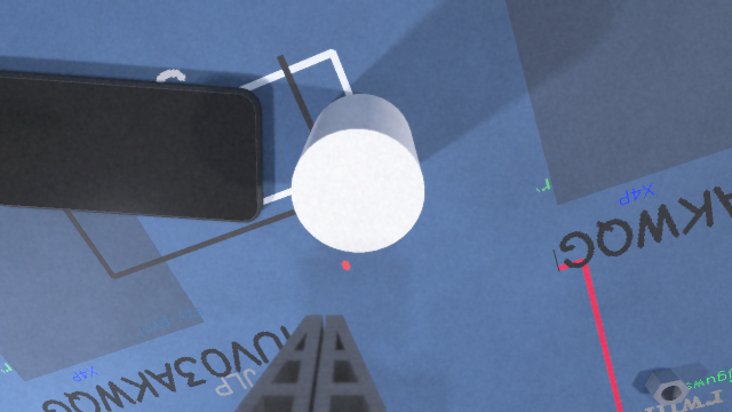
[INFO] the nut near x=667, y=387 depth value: 0.311m
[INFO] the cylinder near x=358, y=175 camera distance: 0.186m
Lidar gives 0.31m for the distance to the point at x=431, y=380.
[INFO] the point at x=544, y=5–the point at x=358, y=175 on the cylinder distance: 0.12m
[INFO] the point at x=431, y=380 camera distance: 0.31m
